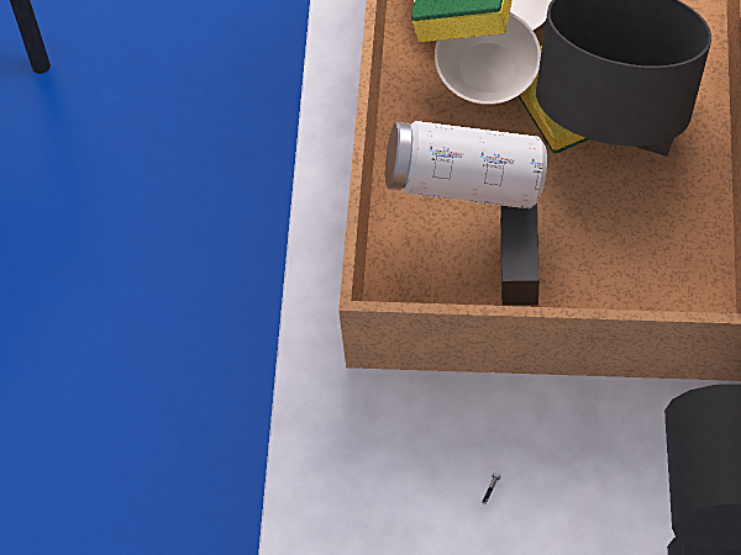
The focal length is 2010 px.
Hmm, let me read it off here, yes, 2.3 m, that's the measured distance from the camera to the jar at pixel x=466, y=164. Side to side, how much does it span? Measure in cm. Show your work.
Depth = 230.0 cm (from the question)
Edges: (461, 199), (470, 128)
Apparent size = sqrt((470 - 461)**2 + (199 - 128)**2) = 72 px
Physical size = depth * apparent size / focal length = 230.0 * 72 / 2010 = 8.2 cm
